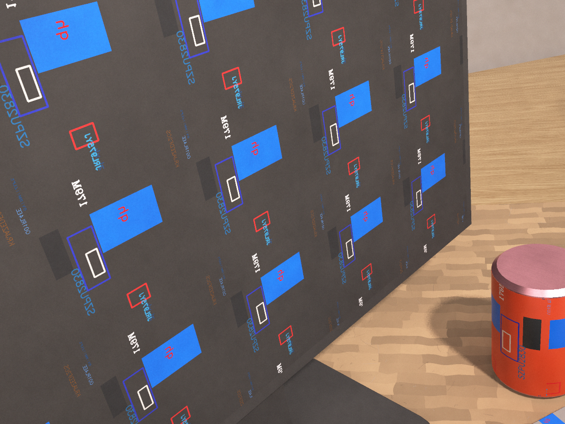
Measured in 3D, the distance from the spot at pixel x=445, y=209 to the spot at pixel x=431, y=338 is 13cm.
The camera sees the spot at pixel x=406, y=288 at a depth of 64.8cm.
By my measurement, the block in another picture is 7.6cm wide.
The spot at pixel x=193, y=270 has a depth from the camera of 34.5cm.
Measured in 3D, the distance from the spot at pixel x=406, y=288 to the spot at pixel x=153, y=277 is 38.8cm.
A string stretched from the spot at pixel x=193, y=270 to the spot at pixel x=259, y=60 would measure 13.1cm.
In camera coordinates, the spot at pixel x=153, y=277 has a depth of 32.6cm.
